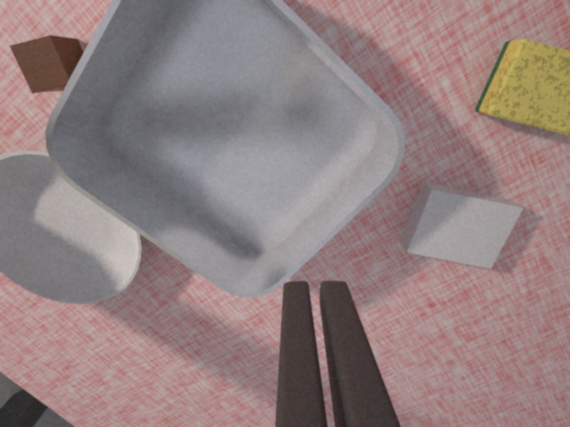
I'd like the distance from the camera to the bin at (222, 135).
30.2 cm.
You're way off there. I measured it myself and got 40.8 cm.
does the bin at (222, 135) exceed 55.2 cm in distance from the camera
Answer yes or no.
No.
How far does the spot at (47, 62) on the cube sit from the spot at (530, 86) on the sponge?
50.1 cm.
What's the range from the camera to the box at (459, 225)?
41.6 cm.
